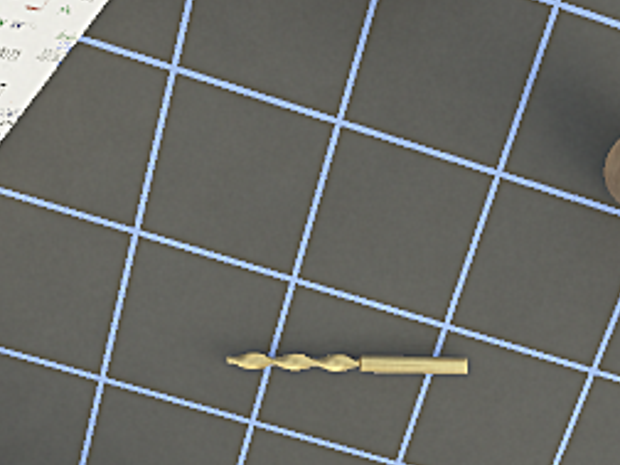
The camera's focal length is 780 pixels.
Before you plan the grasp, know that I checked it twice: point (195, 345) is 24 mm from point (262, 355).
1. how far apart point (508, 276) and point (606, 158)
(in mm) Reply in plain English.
Going straight from point (508, 276) to point (606, 158) covers 50 mm.
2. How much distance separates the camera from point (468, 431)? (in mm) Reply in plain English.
The camera sees point (468, 431) at a depth of 267 mm.
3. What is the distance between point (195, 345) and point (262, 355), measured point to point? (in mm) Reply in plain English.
The direct distance between point (195, 345) and point (262, 355) works out to 24 mm.
